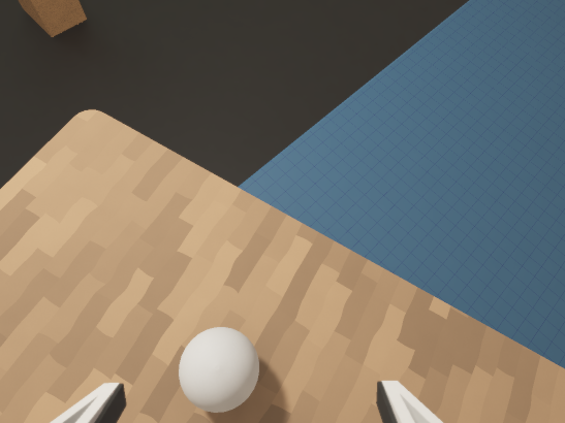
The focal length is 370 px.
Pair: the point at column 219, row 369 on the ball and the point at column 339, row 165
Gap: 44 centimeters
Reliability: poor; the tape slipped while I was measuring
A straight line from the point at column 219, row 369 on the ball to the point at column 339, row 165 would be 16 centimeters long.
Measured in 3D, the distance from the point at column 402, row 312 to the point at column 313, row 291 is 6 centimeters.
